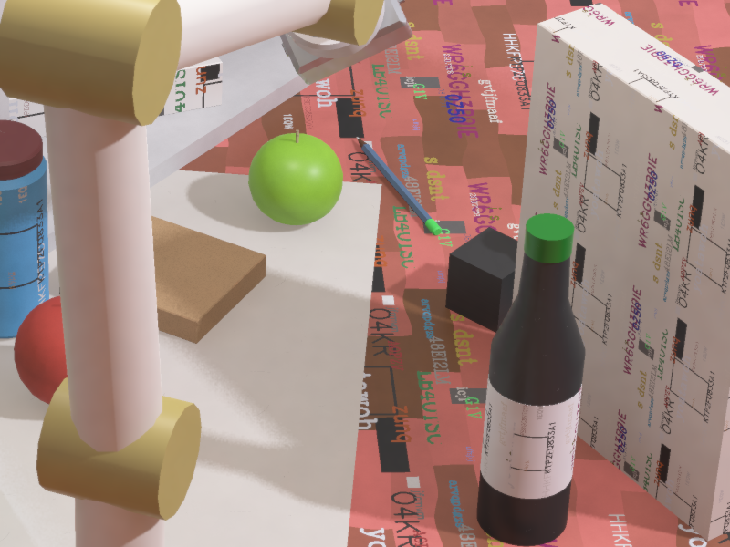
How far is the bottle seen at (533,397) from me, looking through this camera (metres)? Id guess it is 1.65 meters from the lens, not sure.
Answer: about 1.88 meters
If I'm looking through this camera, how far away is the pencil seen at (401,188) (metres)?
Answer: about 2.29 meters
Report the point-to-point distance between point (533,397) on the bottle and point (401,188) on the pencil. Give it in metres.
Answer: about 0.43 meters
